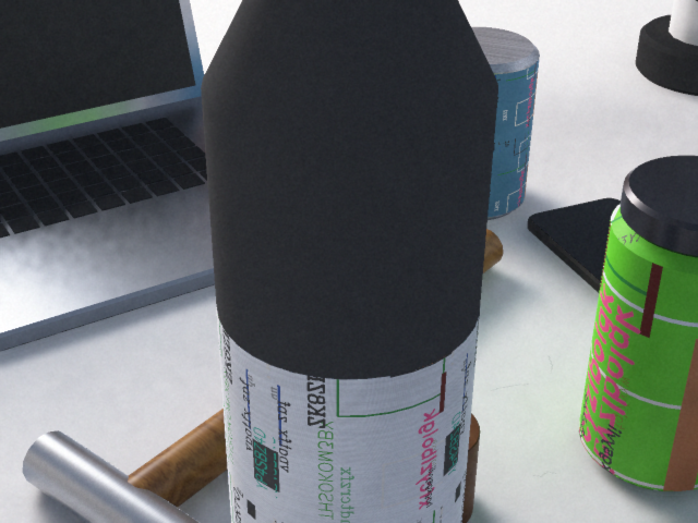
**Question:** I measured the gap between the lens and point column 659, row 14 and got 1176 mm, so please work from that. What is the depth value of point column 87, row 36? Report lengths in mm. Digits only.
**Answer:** 892

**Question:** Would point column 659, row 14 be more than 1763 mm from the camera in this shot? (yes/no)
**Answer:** no

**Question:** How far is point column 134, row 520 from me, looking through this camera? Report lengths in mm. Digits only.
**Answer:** 504

